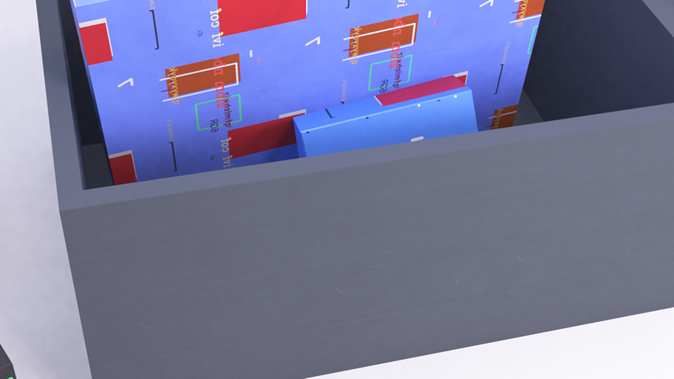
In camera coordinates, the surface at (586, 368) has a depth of 67.3 cm.
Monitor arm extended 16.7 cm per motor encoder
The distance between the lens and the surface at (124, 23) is 54.6 cm.
